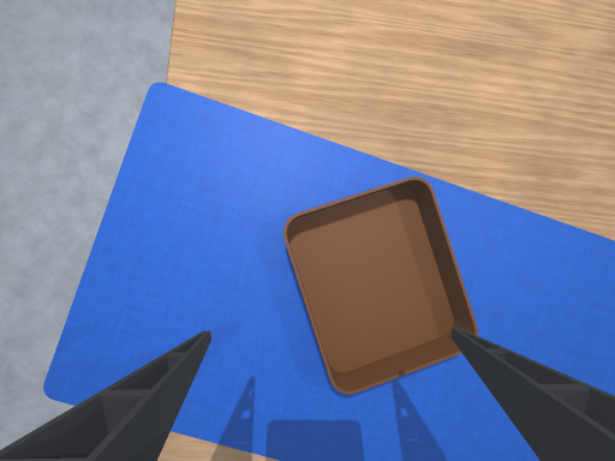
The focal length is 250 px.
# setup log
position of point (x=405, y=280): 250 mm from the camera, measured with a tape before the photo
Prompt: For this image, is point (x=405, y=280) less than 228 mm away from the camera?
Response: No.

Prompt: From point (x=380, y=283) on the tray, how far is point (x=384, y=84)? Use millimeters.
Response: 205

